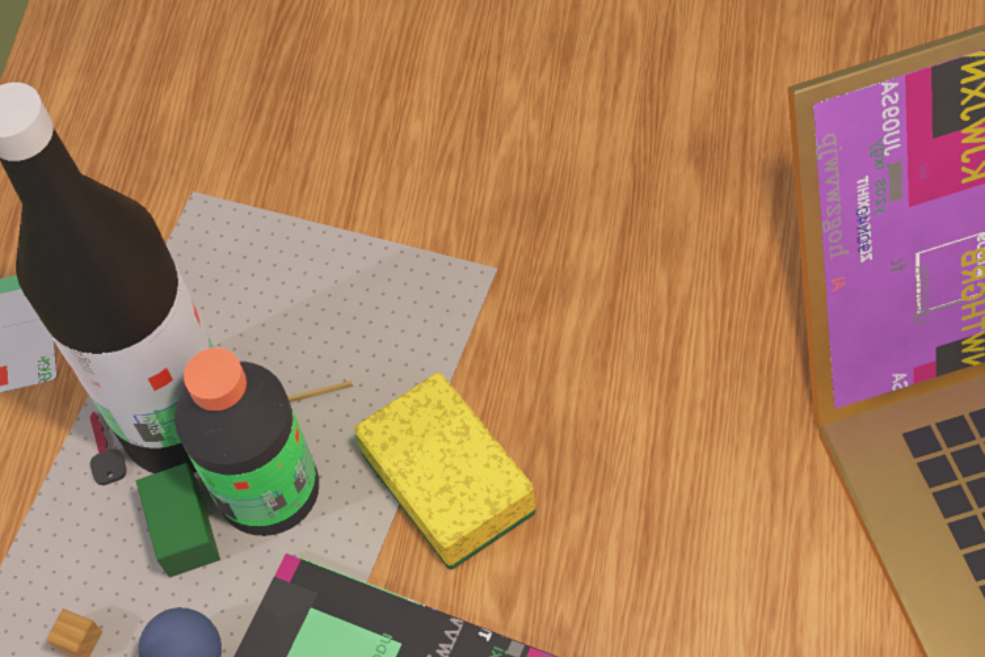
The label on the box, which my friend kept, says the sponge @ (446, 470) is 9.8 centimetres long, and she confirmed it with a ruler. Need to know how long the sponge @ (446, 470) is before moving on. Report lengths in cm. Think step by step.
Real span = 9.8 cm (as stated)
There's nothing to calculate: the length is 9.8 cm.
